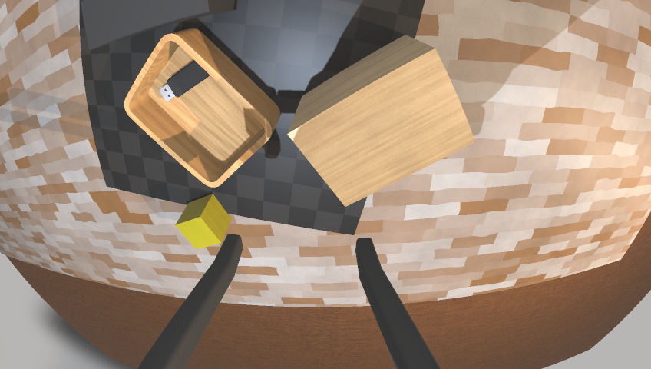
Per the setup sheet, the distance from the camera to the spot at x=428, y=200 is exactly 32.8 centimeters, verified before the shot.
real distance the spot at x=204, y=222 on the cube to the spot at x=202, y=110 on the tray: 12.5 centimeters
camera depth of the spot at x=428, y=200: 32.8 centimeters
